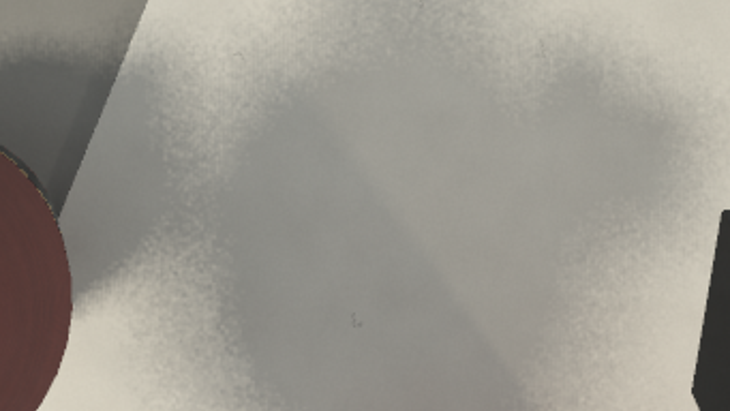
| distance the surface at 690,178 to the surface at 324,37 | 0.1 m |
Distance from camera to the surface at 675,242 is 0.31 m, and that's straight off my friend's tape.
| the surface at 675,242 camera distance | 0.31 m |
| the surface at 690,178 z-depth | 0.31 m |
